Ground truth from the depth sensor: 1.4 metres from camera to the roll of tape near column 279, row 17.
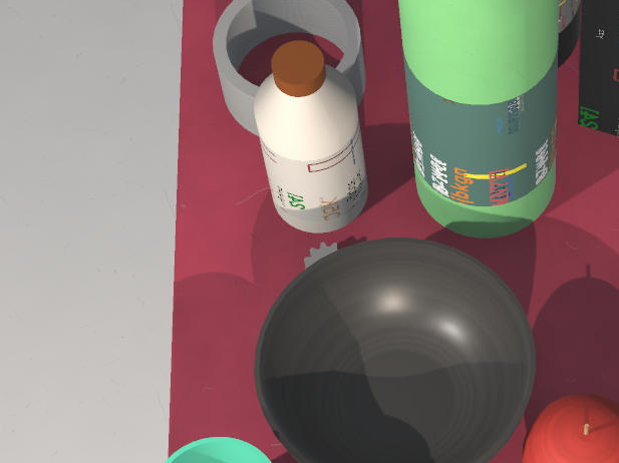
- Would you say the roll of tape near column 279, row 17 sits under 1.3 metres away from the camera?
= Nope.
